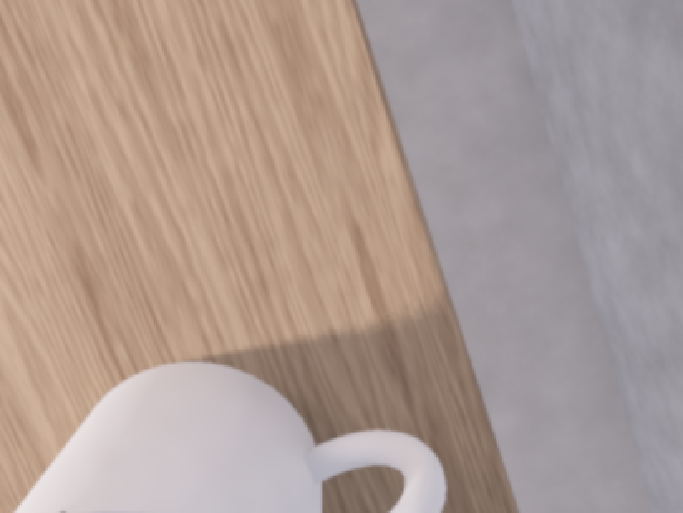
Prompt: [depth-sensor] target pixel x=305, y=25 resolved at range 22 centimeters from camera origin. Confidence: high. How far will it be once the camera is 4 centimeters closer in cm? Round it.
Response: 18 centimeters

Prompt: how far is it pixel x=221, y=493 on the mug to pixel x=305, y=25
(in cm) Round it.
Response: Roughly 13 centimeters

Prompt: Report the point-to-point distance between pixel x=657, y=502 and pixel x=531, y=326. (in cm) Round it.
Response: Roughly 33 centimeters

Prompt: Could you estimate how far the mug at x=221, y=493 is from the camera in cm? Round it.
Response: Roughly 16 centimeters

